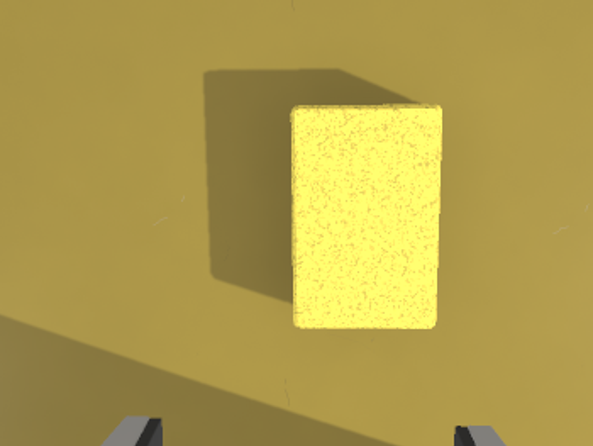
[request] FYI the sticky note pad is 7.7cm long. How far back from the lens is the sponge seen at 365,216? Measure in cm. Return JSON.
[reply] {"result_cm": 31.4}
